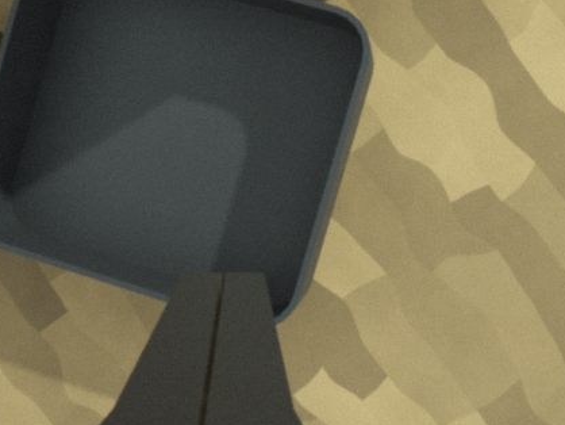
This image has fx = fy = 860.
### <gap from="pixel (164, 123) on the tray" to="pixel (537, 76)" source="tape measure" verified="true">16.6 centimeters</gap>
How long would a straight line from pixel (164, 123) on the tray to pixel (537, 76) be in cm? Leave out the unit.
16.6

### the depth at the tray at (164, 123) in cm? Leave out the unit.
38.7

